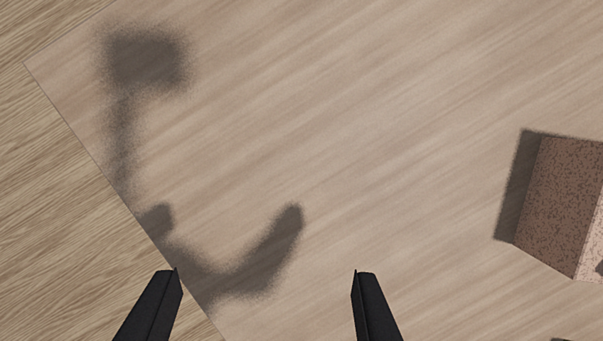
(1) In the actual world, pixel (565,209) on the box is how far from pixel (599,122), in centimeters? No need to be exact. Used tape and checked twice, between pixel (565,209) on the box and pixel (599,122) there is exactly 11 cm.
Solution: 11 cm.
